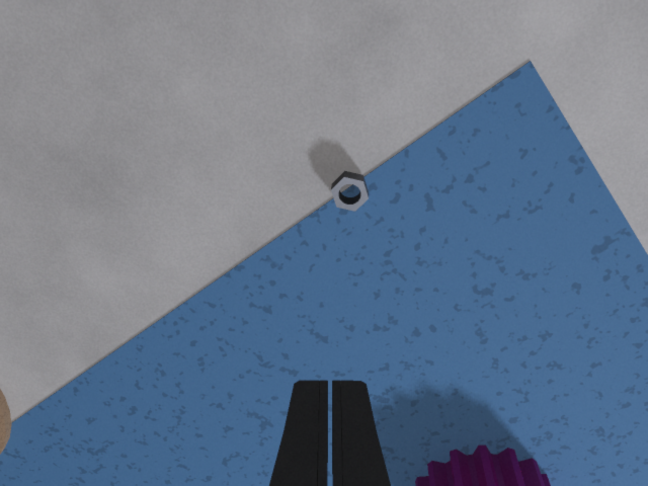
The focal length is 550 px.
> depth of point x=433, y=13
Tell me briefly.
I'd say 13.9cm.
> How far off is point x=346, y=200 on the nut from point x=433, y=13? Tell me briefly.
They're about 5.5cm apart.
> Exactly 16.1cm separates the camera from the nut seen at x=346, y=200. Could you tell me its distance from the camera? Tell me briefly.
The answer is 16.1cm.
